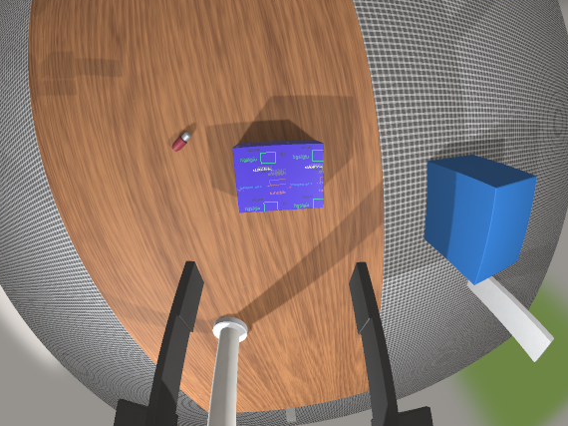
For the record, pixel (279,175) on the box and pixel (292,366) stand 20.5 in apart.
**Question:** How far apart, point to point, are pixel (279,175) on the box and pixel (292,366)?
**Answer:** It comes to 20.5 in.

